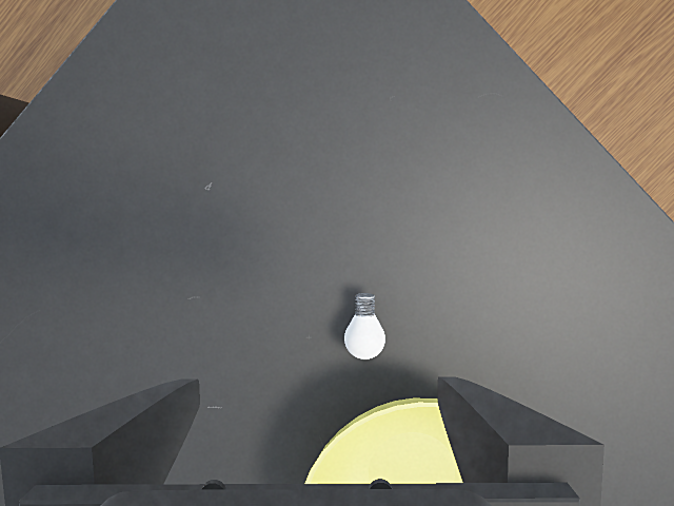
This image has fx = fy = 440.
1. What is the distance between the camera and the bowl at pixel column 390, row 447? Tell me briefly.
I'd say 33.1 centimeters.
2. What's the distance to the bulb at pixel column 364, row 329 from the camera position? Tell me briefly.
Looks like 29.7 centimeters.
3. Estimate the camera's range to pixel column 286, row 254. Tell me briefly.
Estimated at 31.6 centimeters.
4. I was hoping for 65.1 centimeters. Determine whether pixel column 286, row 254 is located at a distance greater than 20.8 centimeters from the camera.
yes
